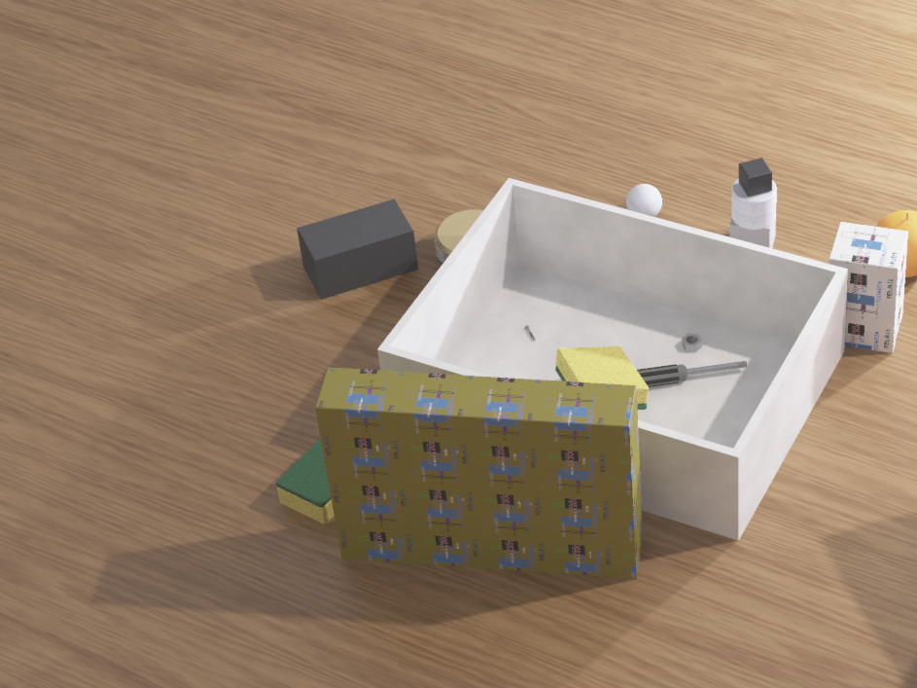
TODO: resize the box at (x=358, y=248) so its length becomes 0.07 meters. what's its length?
0.13 meters
